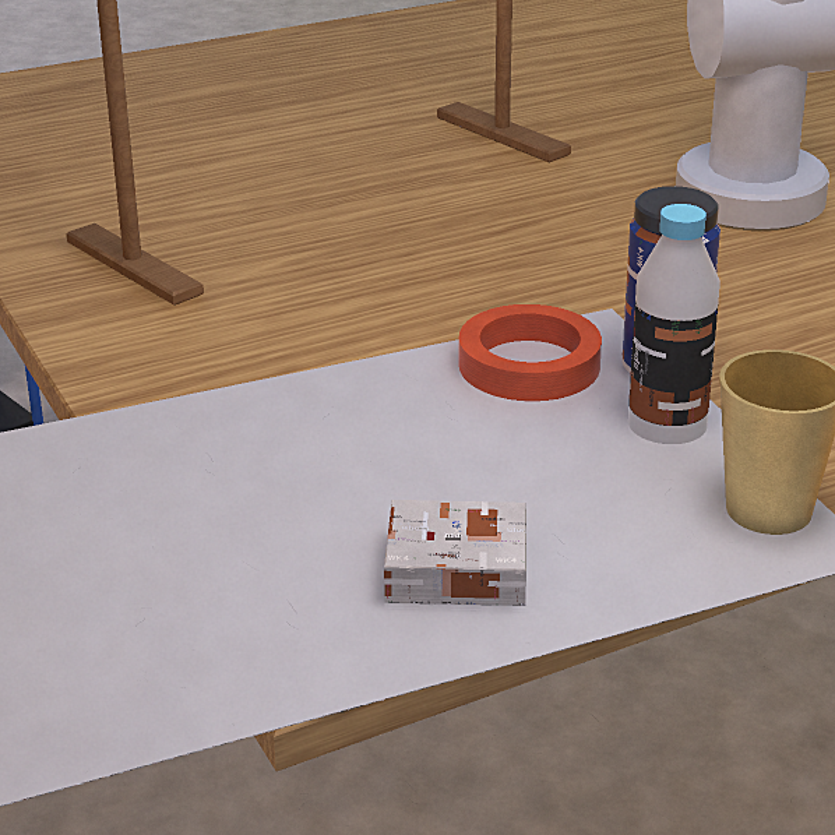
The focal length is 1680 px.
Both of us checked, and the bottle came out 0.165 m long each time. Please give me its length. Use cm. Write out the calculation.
True span ≈ 16.5 cm (as stated)
So the length is 16.5 cm.
